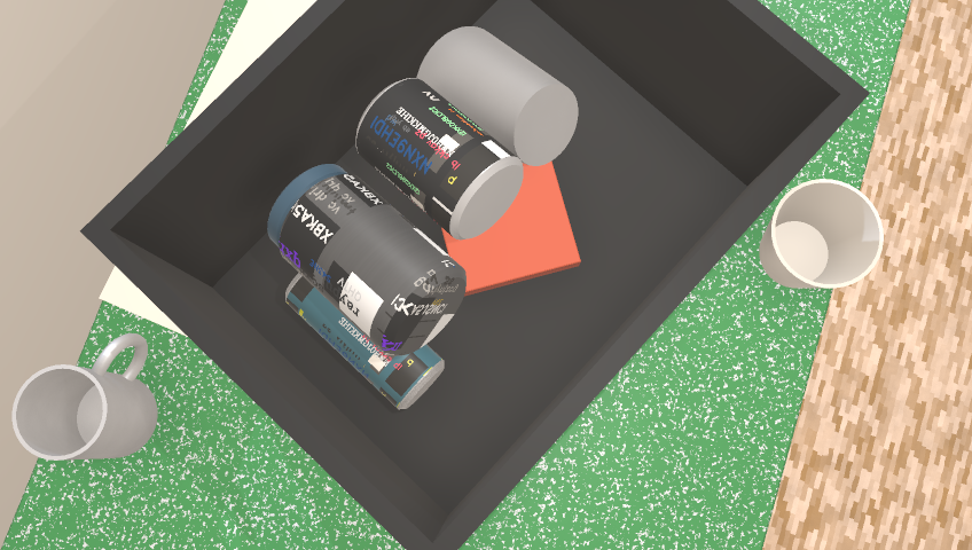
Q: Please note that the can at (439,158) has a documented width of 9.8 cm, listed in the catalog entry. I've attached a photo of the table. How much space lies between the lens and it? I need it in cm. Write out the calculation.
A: Actual size = 9.8 cm (given)
Edge pixels: (405, 194), (470, 120)
Apparent size = √((470 − 405)² + (194 − 120)²) = 98 px
Focal length ≈ 940 px
Depth = focal length × actual size ÷ apparent size = 940 × 9.8 ÷ 98 = 94.0 cm
